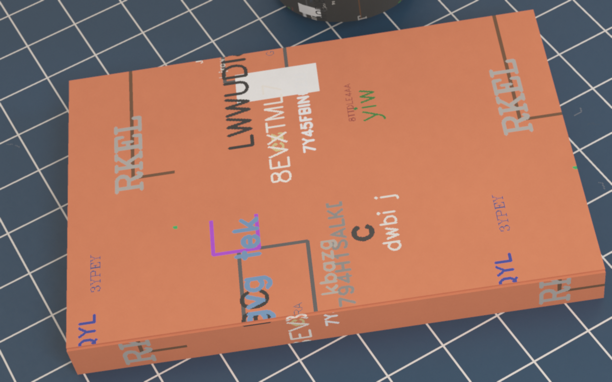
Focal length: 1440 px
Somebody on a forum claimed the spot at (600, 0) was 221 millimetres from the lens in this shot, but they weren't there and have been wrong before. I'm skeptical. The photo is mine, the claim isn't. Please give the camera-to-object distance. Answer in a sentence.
The distance from the camera to the spot at (600, 0) is 681 millimetres.
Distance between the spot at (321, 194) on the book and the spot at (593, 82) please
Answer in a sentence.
As the crow flies, the spot at (321, 194) on the book to the spot at (593, 82) is 140 millimetres.
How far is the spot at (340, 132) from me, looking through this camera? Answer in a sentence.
The distance from the camera to the spot at (340, 132) is 625 millimetres.
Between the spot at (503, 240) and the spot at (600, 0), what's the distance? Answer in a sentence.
Taking depth into account, the spot at (503, 240) and the spot at (600, 0) are 161 millimetres apart.
